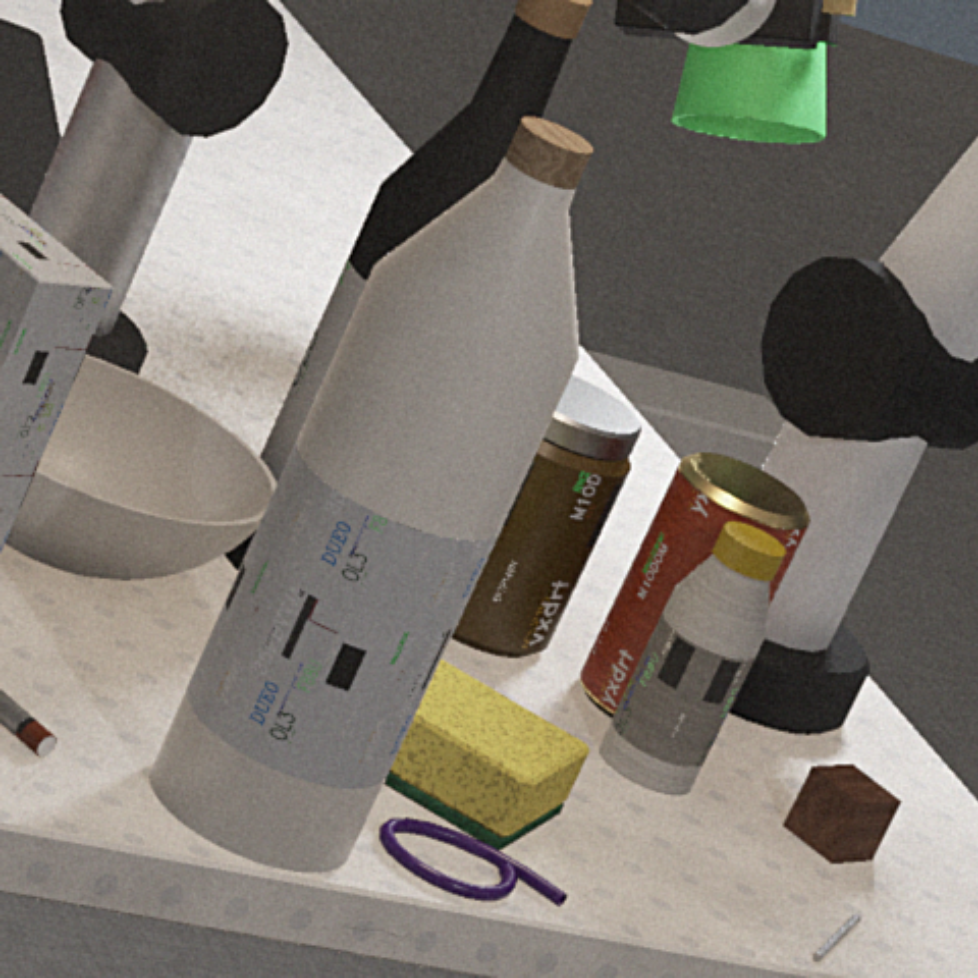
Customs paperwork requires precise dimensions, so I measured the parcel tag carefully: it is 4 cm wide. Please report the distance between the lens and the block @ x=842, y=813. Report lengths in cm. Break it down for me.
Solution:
Actual size ≈ 4.4 cm
Edges: (799, 792), (884, 835)
Apparent size = √((884 − 799)² + (835 − 792)²) = 95 px
Focal length ≈ 4870 px
Depth = focal length × actual size / apparent size = 4870 × 4.4 / 95 = 225.6 cm
